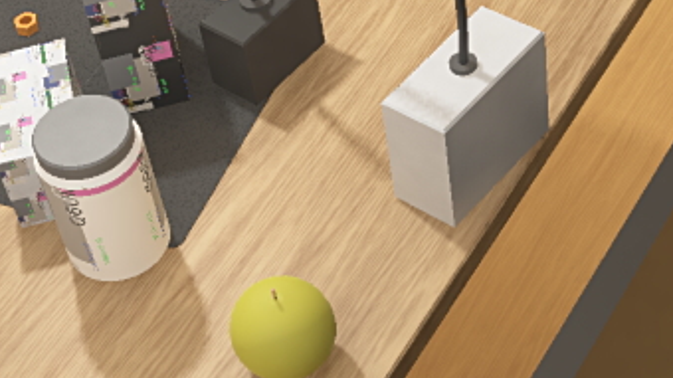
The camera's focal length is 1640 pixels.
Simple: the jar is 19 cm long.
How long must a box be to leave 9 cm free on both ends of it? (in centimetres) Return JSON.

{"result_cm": 37}

